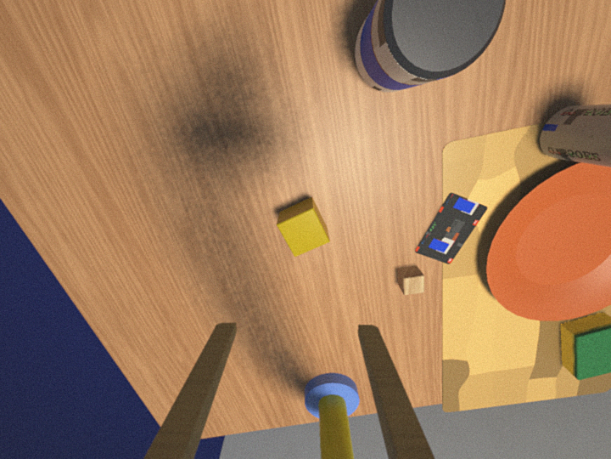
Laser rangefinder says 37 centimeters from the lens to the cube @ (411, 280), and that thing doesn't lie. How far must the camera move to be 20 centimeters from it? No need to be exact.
17 centimeters
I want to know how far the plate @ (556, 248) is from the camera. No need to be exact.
38 centimeters
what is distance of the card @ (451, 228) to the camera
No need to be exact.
37 centimeters
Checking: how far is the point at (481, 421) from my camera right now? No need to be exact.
69 centimeters
